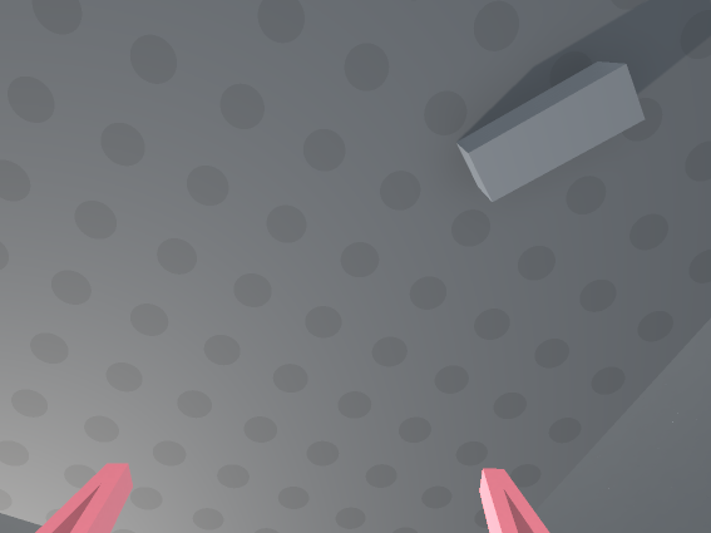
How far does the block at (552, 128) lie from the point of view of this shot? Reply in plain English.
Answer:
The block at (552, 128) sits about 304 mm away.
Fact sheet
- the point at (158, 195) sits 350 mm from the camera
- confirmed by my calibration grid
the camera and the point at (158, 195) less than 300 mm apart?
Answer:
No.
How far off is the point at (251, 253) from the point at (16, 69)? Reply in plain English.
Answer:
It comes to 181 mm.
